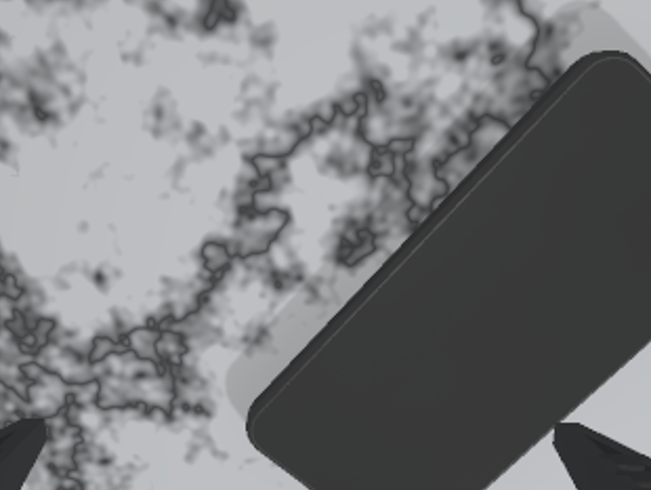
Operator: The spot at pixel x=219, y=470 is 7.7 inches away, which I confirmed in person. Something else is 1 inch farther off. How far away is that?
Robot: 8.7 inches.
